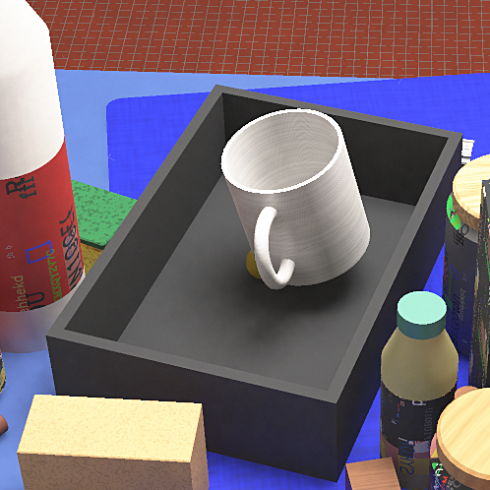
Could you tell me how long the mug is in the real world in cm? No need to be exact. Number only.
12
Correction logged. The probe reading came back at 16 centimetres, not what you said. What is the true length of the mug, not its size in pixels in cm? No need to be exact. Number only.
16
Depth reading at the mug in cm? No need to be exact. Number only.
145
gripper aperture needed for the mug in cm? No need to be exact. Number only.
11
